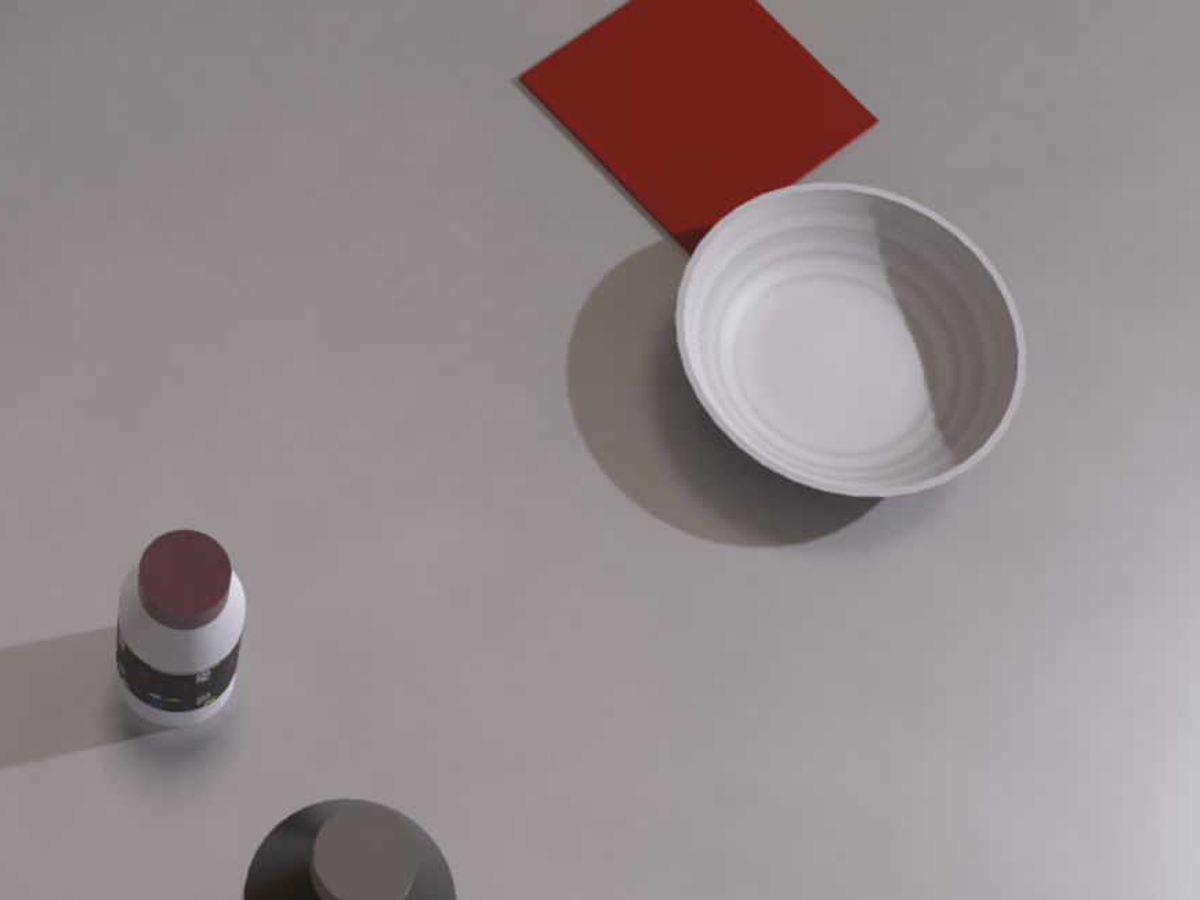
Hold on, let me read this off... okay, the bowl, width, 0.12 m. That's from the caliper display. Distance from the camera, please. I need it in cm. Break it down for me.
Actual size = 12.0 cm (from the question)
Opposite edges: (691, 260), (1009, 419)
Size in pixels = sqrt((1009 - 691)^2 + (419 - 260)^2) = 356 px
Focal length: about 2540 px
Depth = focal length * actual size / size in pixels = 2540 * 12.0 / 356 = 85.6 cm
